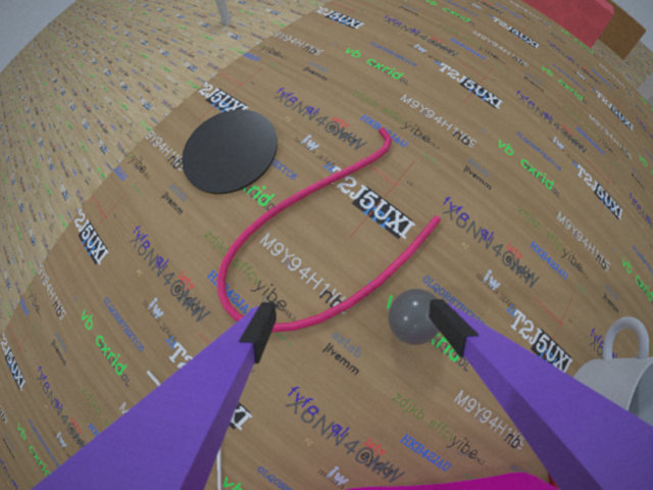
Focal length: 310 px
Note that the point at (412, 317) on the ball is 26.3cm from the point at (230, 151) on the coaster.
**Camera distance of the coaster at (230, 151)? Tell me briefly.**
33.4cm from the camera.

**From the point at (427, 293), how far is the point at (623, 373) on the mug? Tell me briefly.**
23.1cm

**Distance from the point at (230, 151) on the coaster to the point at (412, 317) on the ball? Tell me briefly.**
26.3cm

